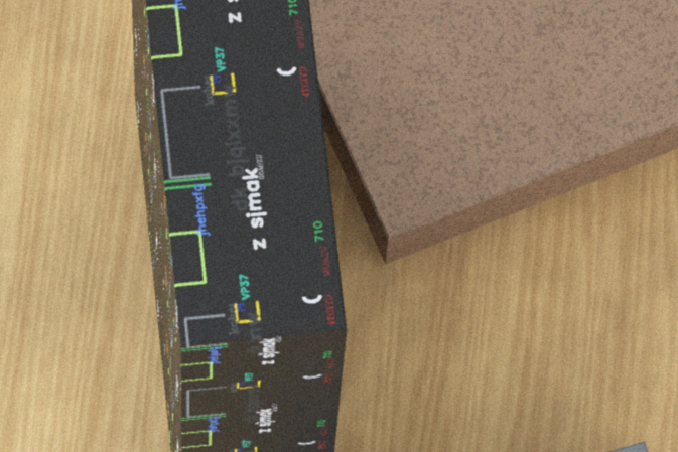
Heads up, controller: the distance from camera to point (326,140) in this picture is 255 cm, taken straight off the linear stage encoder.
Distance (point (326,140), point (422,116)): 7 cm
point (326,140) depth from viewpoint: 255 cm
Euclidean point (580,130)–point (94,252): 26 cm
